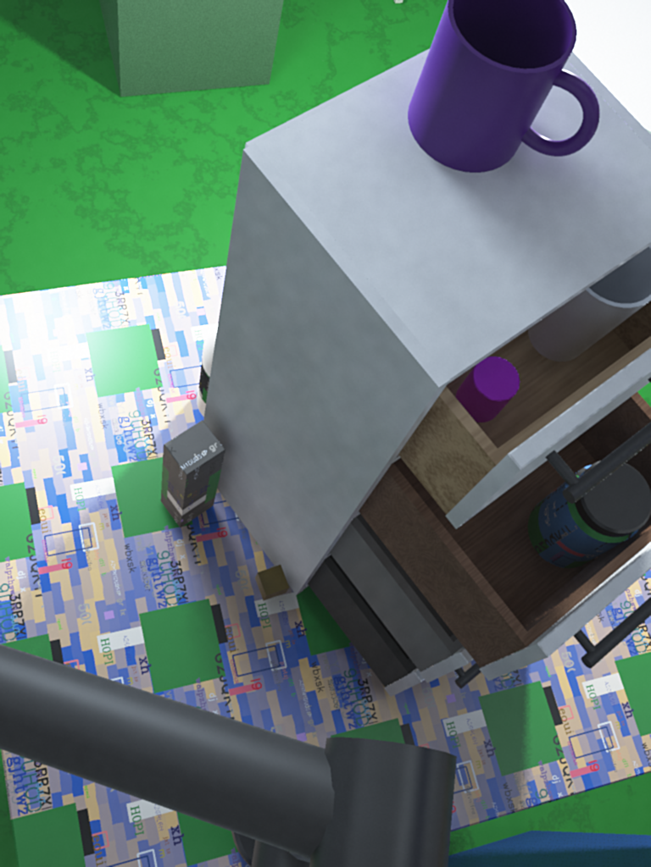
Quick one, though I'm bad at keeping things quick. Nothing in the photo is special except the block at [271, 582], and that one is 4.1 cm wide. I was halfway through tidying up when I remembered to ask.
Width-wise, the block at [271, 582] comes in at 4.1 cm.
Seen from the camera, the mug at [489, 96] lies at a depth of 74.1 cm.
